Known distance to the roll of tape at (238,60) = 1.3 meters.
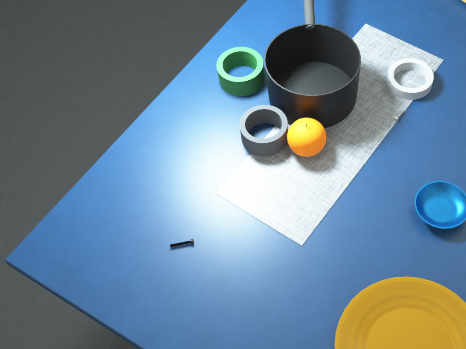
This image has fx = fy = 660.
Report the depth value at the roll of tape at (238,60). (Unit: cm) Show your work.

Distance from the camera = 130.0 cm, as given
Answer: 130.0 cm
